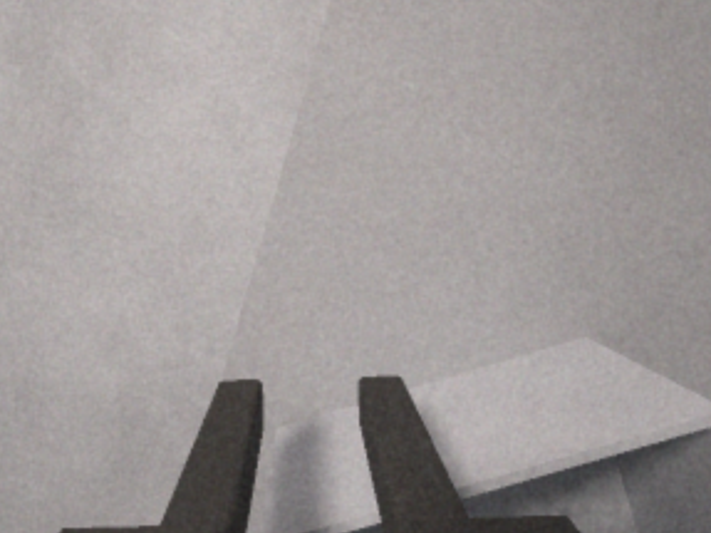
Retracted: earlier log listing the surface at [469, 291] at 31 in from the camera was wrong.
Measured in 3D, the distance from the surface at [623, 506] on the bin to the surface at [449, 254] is 5 in.
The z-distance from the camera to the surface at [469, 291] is 8 in.
